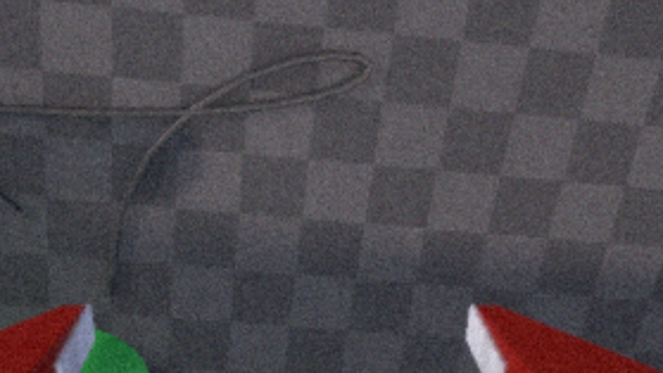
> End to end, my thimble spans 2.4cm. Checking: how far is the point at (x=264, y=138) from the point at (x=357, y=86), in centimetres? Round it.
around 4cm
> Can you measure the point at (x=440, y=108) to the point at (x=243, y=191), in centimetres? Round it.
around 8cm
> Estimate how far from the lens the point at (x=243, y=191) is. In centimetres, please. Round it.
around 22cm
